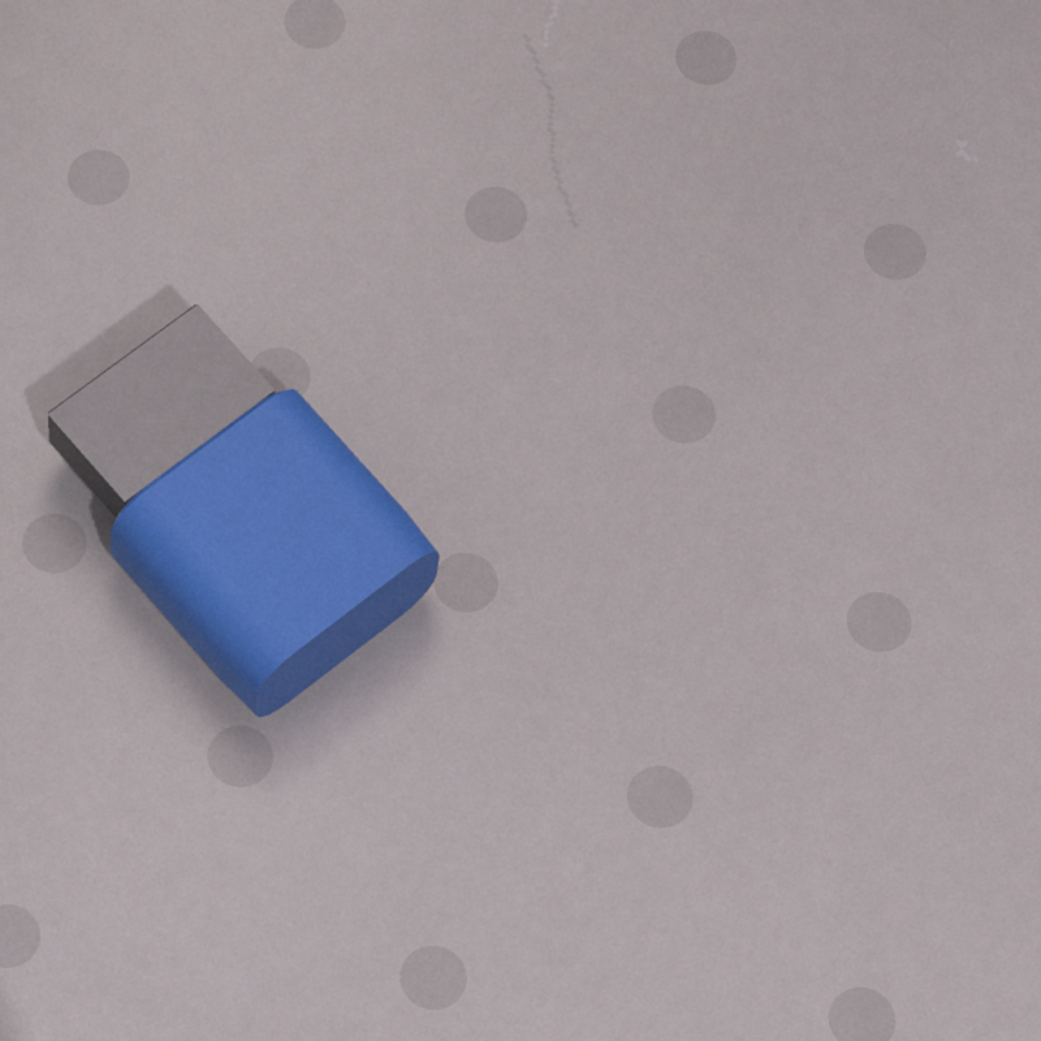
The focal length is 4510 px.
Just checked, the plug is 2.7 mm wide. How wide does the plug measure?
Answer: It looks closer to 2.7 cm, so I'd double-check that 2.7 mm.
